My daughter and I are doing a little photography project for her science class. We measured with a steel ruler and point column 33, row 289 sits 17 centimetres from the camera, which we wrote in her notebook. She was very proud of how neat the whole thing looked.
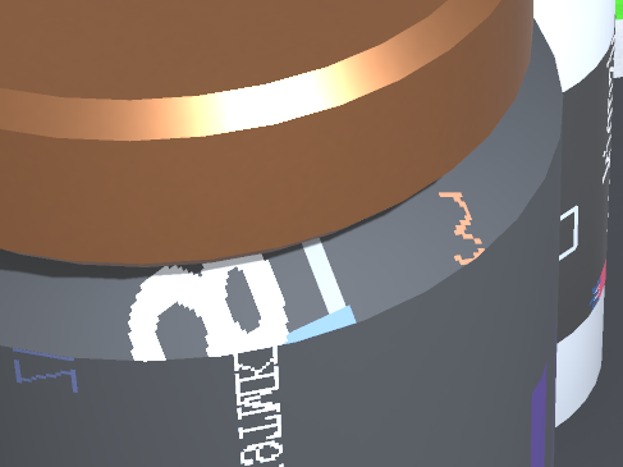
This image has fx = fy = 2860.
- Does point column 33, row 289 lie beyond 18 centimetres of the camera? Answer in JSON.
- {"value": false}
